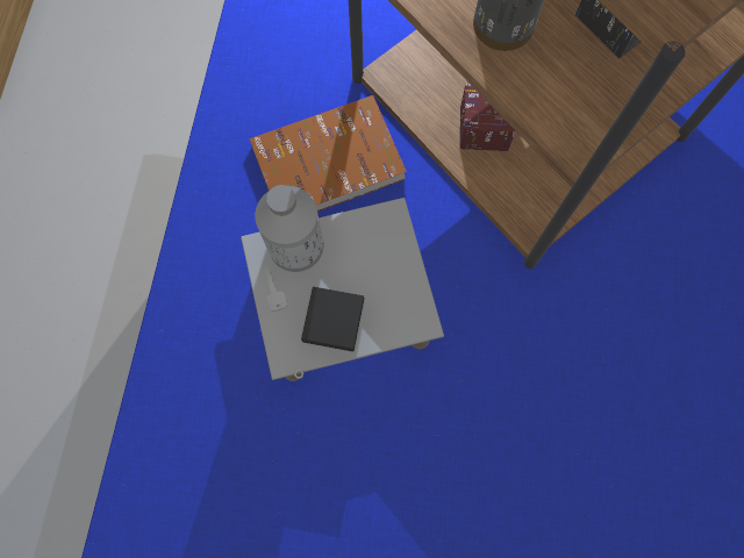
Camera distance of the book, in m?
1.04 metres
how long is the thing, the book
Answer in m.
0.183 metres
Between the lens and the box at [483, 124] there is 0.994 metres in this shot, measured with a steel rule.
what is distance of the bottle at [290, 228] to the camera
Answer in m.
0.816 metres
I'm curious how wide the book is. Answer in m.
0.13 metres
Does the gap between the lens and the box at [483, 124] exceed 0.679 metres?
Yes
